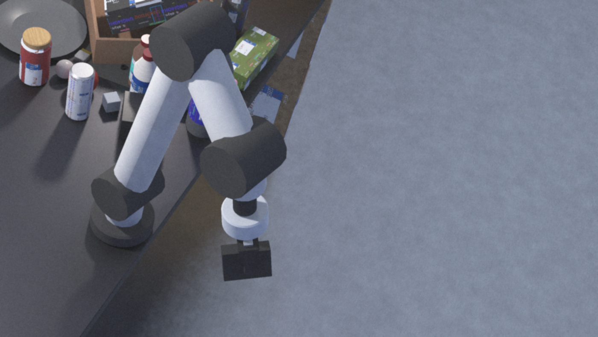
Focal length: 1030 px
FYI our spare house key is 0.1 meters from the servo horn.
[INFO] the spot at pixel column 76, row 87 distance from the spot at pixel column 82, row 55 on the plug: 0.2 meters
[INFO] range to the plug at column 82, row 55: 2.4 meters
